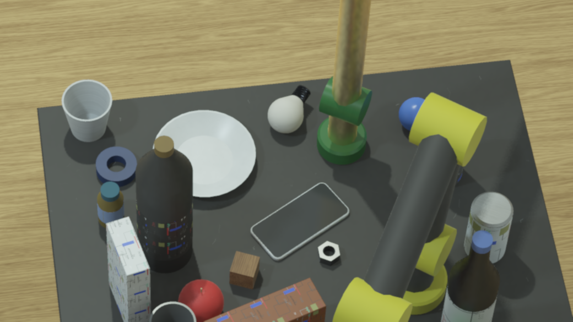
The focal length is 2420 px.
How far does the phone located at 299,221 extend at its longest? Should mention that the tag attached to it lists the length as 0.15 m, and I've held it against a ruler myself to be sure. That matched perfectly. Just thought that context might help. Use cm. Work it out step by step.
Physical span ≈ 15.0 cm (your figure)
No estimate is needed, so the answer is 15.0 cm.
